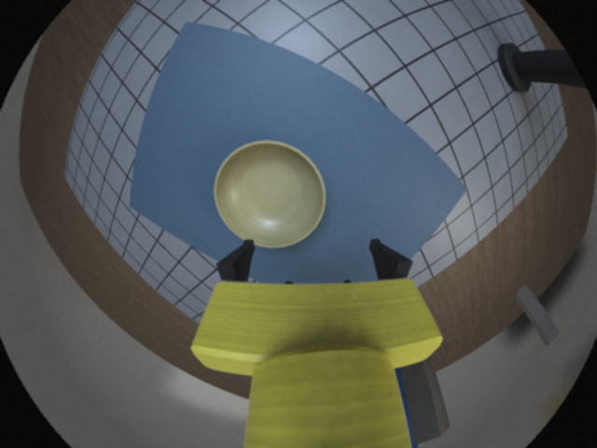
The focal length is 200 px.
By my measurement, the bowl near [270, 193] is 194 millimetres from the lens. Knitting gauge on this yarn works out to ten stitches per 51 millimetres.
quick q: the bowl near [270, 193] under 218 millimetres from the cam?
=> Yes
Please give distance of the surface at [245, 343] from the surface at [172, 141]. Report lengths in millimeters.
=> 212 millimetres
